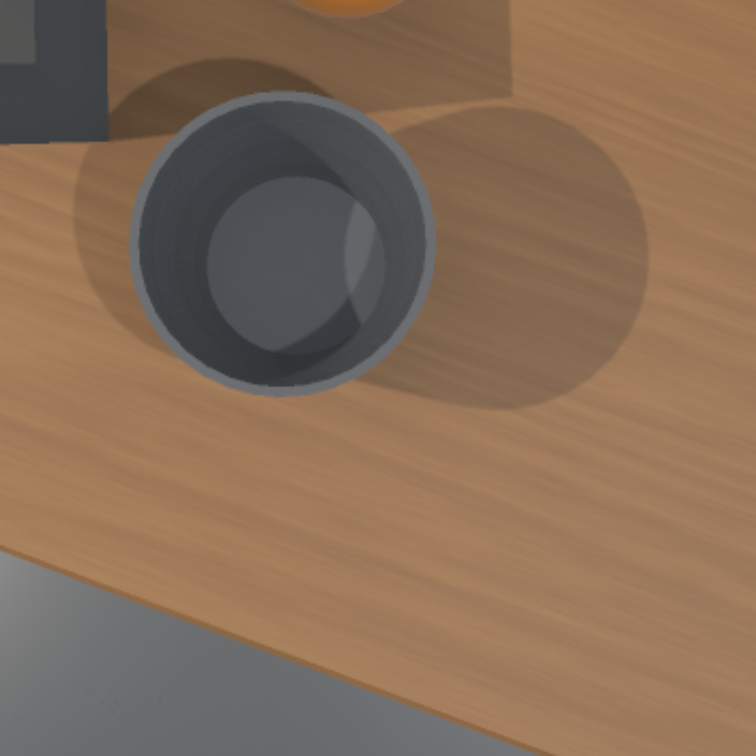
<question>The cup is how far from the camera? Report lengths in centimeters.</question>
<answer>approx. 93 cm</answer>
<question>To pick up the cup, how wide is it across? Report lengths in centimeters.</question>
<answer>approx. 9 cm</answer>
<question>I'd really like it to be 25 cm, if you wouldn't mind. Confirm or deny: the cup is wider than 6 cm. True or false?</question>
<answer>true</answer>
